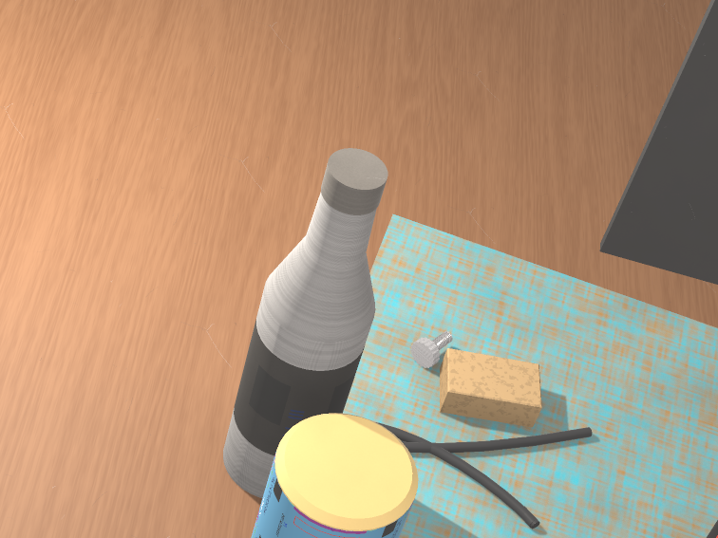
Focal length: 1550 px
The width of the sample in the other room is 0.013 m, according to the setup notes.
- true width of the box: 0.041 m
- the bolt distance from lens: 0.98 m
